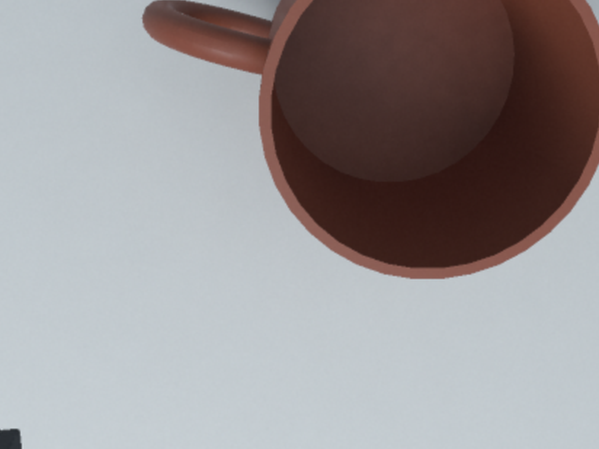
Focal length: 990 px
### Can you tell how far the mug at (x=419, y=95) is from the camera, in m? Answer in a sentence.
I'd say 0.35 m.

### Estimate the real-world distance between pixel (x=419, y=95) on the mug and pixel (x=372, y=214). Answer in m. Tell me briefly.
Looks like 0.06 m.

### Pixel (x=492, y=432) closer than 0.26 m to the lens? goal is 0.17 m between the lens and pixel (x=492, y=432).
no

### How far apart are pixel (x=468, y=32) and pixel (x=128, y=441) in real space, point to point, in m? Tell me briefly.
0.2 m or so.

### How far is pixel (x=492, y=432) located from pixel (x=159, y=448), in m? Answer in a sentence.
I get 0.13 m.

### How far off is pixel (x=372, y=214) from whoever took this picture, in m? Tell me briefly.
Close to 0.31 m.

